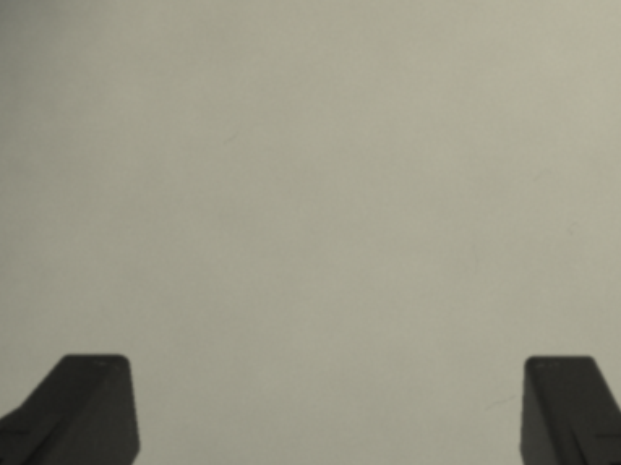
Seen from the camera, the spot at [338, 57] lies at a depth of 18.1 cm.
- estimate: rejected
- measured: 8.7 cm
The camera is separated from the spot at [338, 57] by 8.7 cm.
